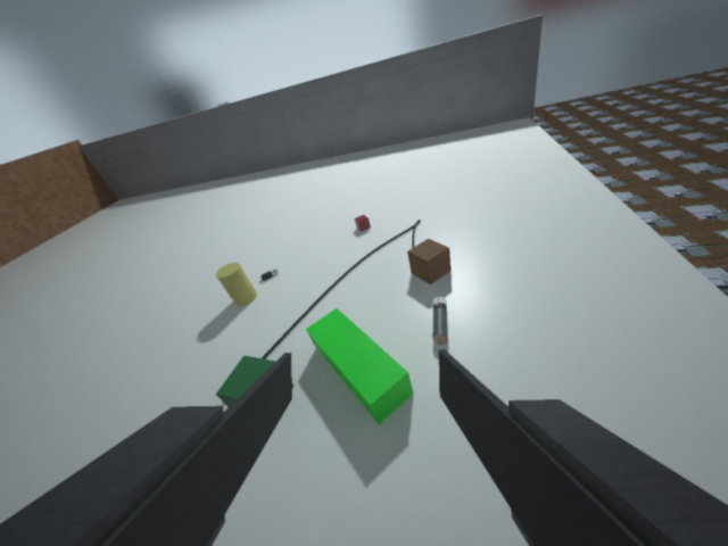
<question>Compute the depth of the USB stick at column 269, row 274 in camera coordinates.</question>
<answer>56.4cm</answer>
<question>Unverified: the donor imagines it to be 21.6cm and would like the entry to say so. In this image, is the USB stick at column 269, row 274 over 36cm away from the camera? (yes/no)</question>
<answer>Yes</answer>
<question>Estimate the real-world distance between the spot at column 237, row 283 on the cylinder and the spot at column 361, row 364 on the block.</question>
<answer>28.4cm</answer>
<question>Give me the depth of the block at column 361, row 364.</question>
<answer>31.7cm</answer>
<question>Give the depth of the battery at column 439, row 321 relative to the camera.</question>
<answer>36.6cm</answer>
